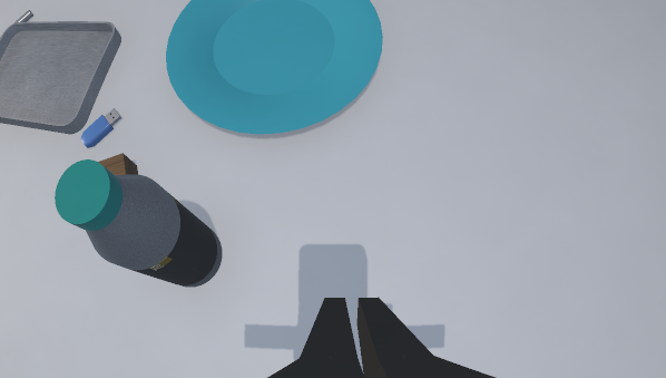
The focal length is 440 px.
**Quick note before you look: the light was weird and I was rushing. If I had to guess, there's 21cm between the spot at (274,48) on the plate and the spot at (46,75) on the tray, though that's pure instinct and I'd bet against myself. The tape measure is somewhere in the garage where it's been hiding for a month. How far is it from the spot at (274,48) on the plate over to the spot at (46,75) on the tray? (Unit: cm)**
The distance is about 24.6cm.

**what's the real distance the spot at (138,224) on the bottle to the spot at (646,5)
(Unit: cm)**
Just about 58cm.

